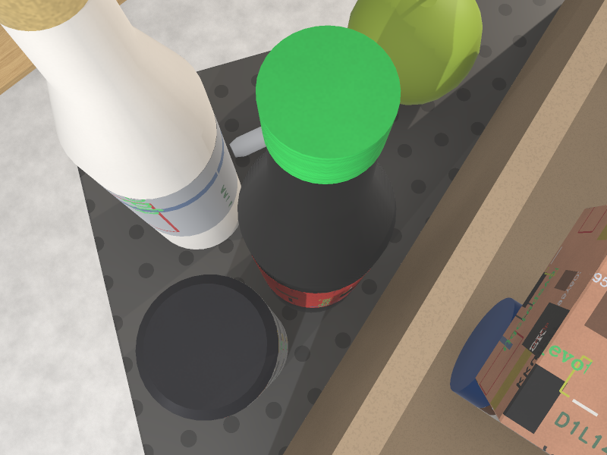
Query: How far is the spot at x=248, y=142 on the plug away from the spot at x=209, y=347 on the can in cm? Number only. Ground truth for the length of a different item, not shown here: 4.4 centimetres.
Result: 17.7
